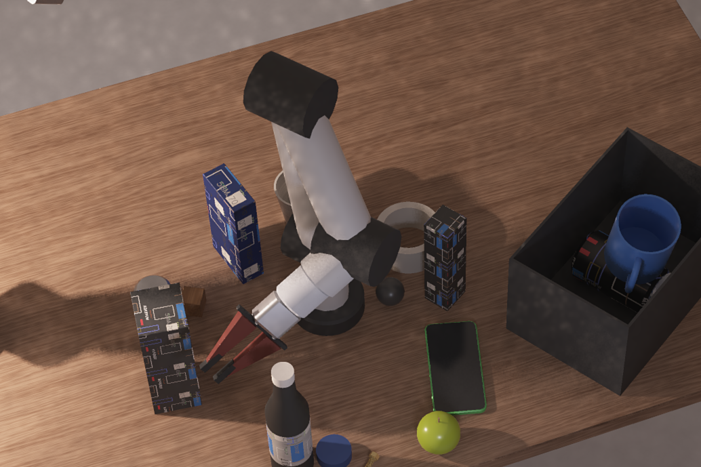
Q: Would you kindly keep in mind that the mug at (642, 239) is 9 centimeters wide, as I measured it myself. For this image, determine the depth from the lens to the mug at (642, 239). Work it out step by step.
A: True span ≈ 9.0 cm, as given
Edges: (611, 229), (669, 256)
Span in the image = sqrt((669 - 611)^2 + (256 - 229)^2) = 64 px
Focal length ≈ 2090 px
Distance from the camera = focal length * true span / span in the image = 2090 * 9.0 / 64 = 293.9 cm
